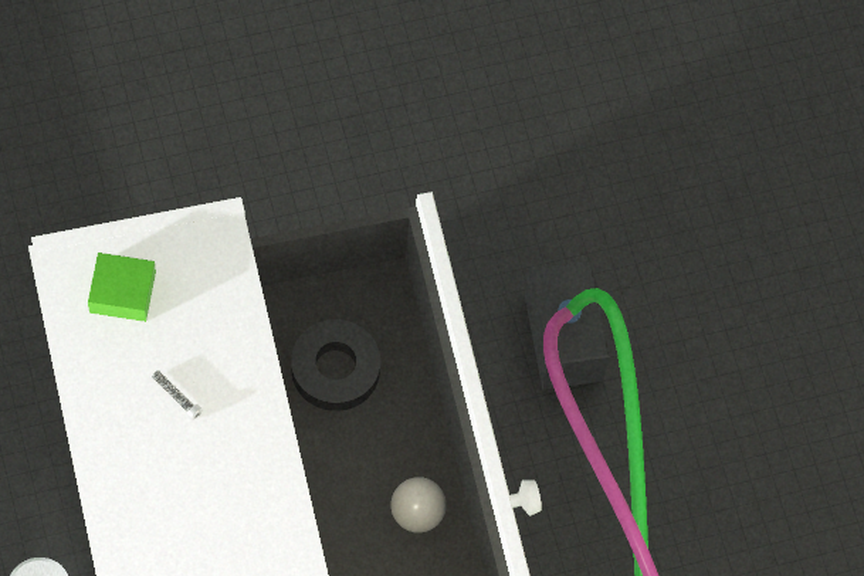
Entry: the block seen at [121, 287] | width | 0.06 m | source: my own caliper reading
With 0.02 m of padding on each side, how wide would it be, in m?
0.1 m

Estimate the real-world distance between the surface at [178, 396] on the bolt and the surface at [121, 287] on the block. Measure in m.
0.13 m

